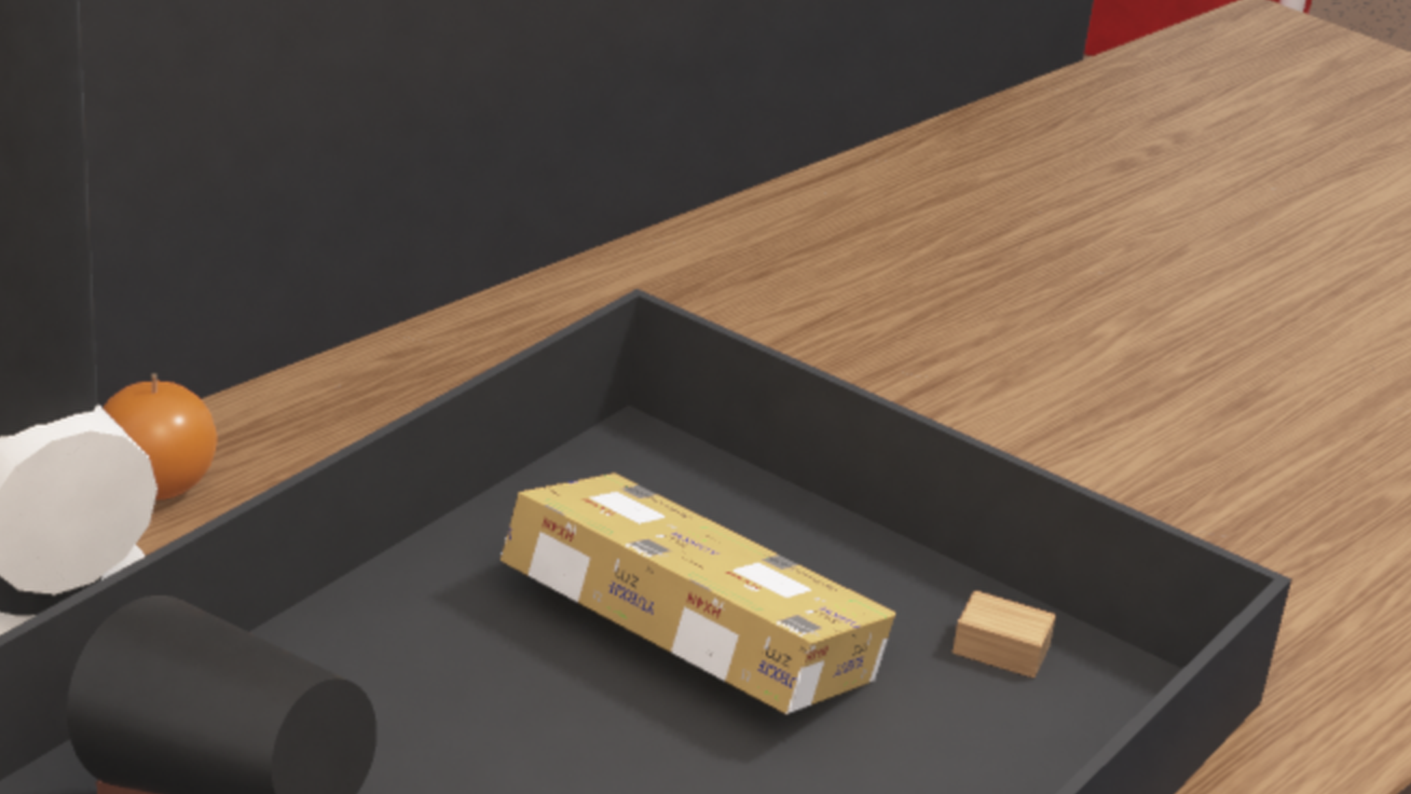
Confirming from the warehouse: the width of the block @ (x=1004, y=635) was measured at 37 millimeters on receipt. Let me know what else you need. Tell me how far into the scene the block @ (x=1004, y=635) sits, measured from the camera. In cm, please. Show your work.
Real size: about 3.7 cm (from the question)
Opposite edges: (958, 620), (1047, 647)
Apparent size = sqrt((1047 - 958)^2 + (647 - 620)^2) = 93 px
Focal length: about 2470 px
Distance = focal length * real size / apparent size = 2470 * 3.7 / 93 = 98.3 cm
